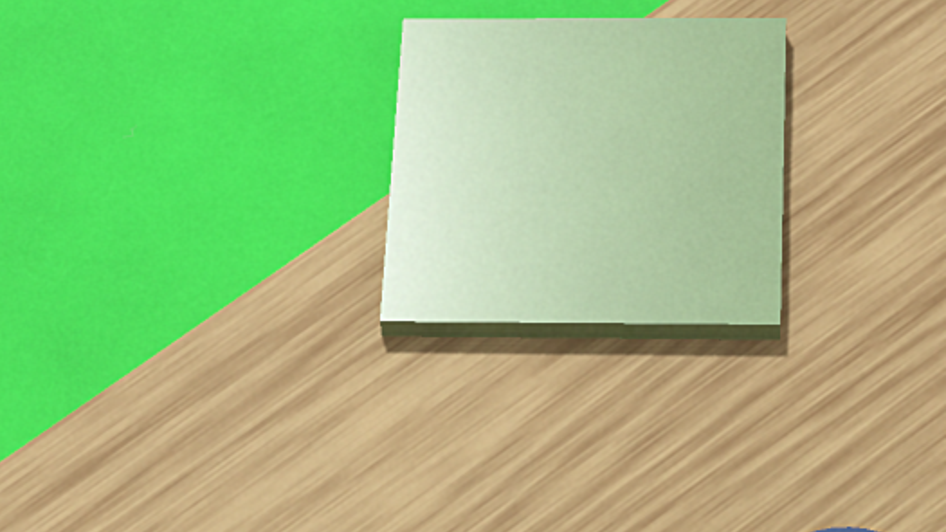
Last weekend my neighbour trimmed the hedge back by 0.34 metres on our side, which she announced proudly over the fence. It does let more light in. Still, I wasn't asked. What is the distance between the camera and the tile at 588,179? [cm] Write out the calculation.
Real size ~ 7.6 cm
Edges: (391, 175), (782, 179)
Size in the image = sqrt((782 - 391)**2 + (179 - 175)**2) = 391 px
Focal length ~ 4800 px
Depth = focal length * real size / size in the image = 4800 * 7.6 / 391 = 93.3 cm
